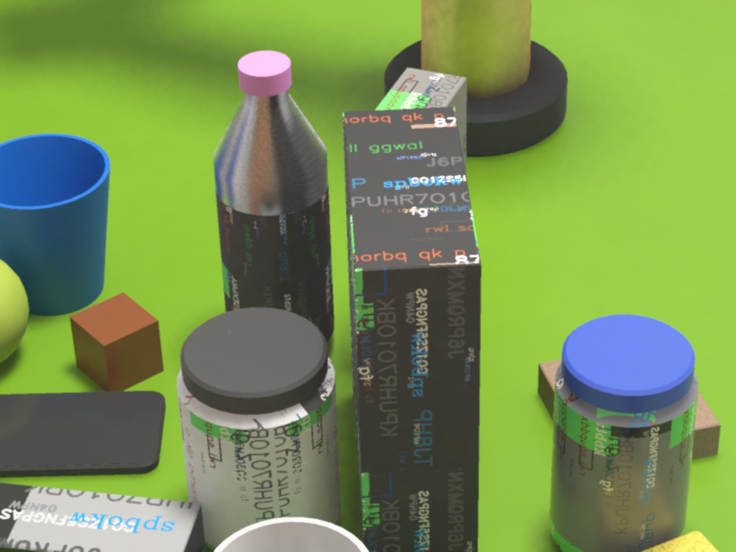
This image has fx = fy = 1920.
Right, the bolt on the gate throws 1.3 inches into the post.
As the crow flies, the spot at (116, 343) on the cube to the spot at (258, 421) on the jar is 7.7 inches.
